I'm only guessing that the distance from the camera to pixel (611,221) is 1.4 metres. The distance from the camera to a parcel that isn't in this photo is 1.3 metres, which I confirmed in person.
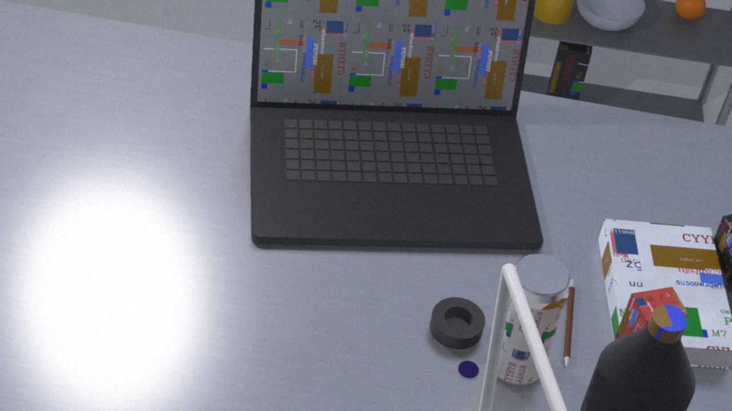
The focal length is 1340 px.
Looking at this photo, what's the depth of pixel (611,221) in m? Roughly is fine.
1.6 metres

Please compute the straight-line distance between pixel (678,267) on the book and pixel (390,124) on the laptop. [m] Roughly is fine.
0.4 metres

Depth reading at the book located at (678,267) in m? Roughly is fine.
1.6 metres

